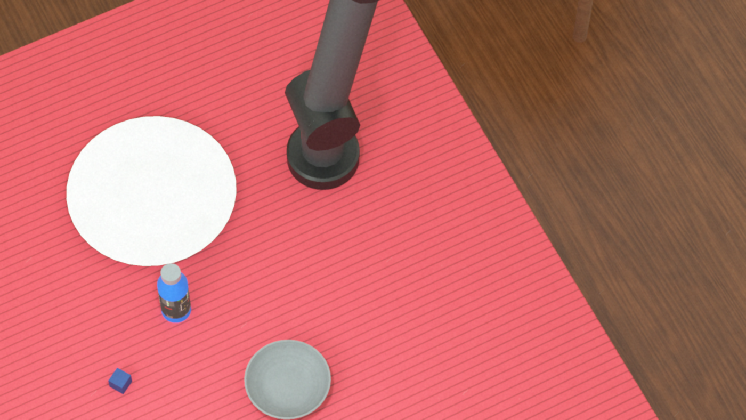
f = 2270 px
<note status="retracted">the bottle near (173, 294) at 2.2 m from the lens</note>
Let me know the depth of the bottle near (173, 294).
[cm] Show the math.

Physical span ≈ 4.5 cm
Edge pixels: (159, 295), (188, 290)
Span in the image = √((188 − 159)² + (295 − 290)²) = 29 px
Depth = focal length × physical span ÷ span in the image = 2270 × 4.5 ÷ 29 = 352.2 cm
